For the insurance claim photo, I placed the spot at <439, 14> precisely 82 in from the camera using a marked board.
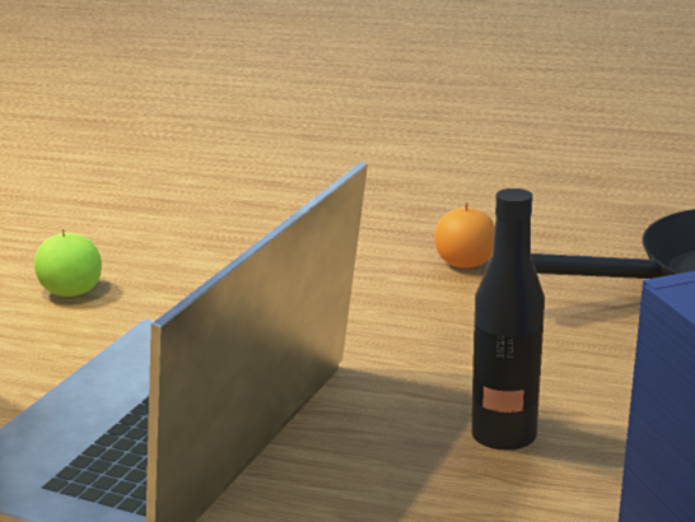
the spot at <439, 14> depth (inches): 82
